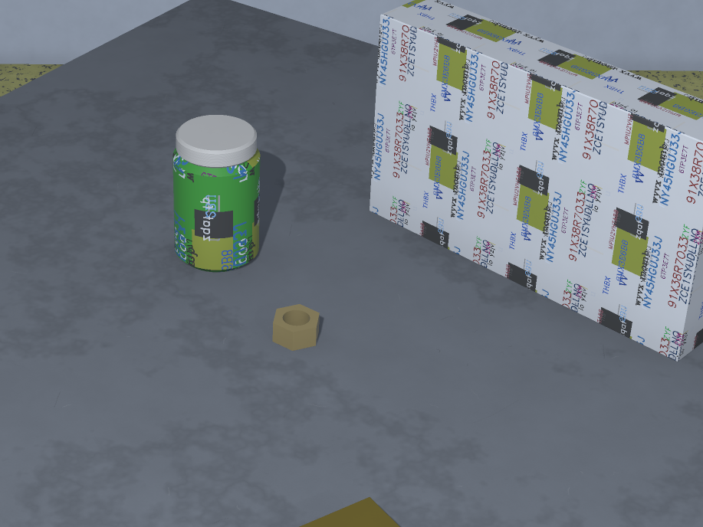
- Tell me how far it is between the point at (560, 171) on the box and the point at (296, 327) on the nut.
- approximately 22.5 centimeters
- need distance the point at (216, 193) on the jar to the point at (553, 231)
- approximately 25.6 centimeters
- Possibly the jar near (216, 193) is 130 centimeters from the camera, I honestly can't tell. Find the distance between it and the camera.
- approximately 121.5 centimeters
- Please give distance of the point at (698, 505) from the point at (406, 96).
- approximately 40.3 centimeters
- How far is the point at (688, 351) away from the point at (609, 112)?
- approximately 19.2 centimeters
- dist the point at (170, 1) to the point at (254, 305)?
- approximately 204.5 centimeters
